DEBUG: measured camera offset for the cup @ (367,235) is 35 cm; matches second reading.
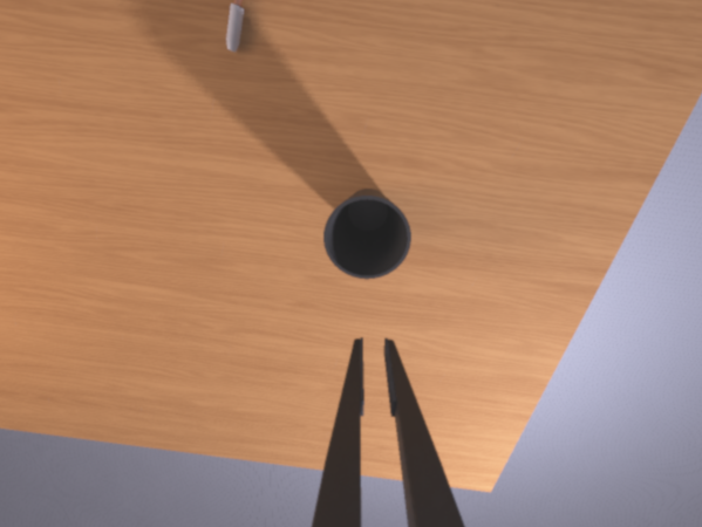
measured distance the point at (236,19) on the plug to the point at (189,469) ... 290 cm.
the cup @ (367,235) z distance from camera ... 35 cm.
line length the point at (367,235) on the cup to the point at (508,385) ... 34 cm.
